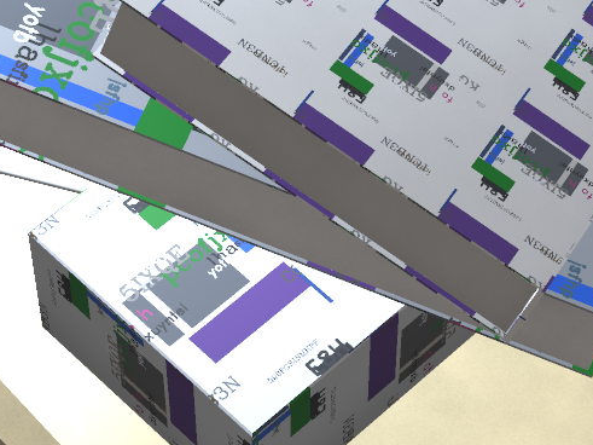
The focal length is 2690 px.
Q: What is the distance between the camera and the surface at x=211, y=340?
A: 937 millimetres.
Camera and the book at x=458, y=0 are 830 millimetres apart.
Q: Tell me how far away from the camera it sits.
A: The answer is 830 millimetres.
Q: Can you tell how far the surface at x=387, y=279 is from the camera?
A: The depth is 825 millimetres.
